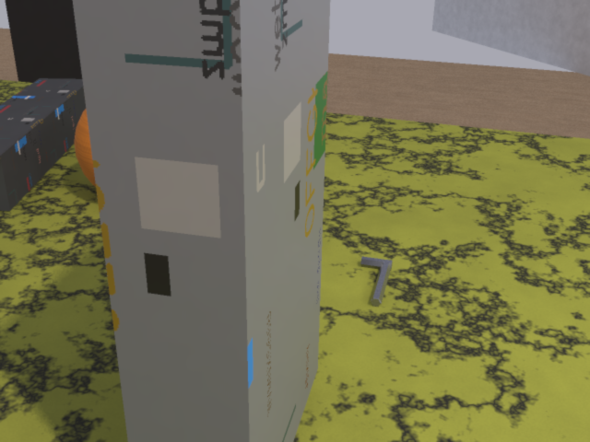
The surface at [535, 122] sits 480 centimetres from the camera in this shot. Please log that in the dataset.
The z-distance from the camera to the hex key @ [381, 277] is 50 centimetres.
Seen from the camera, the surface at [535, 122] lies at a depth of 480 centimetres.
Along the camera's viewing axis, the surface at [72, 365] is 42 centimetres out.
